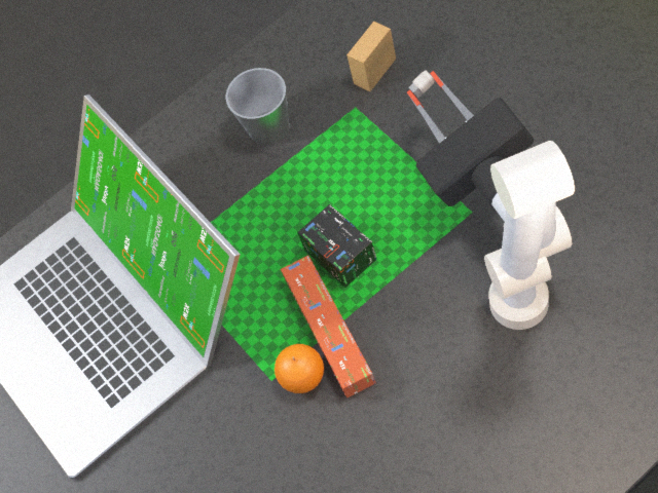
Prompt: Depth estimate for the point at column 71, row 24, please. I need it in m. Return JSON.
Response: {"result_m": 2.84}

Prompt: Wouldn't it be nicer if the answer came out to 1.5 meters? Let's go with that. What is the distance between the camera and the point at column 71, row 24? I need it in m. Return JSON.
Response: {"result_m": 2.84}

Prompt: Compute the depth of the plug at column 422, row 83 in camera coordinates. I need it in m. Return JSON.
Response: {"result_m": 1.53}

